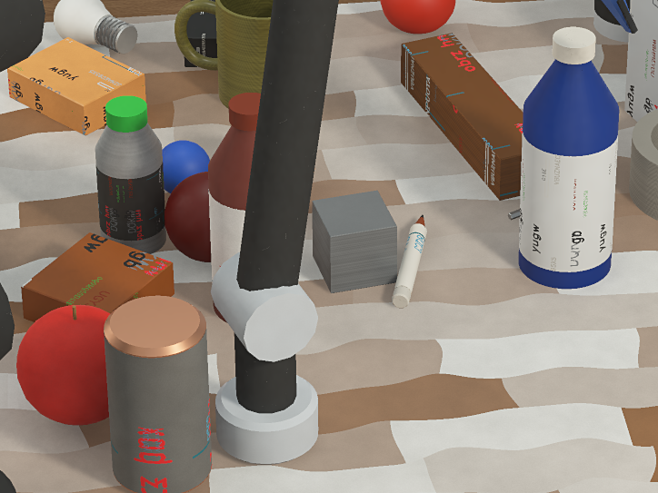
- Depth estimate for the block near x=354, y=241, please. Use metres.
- 2.09 meters
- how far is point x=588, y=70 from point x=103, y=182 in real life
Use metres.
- 0.37 meters
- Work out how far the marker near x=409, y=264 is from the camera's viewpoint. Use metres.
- 2.12 meters
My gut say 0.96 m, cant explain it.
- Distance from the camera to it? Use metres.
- 2.12 meters
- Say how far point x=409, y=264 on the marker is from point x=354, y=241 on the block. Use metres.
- 0.05 meters
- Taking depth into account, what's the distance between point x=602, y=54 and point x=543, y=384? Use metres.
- 0.46 meters
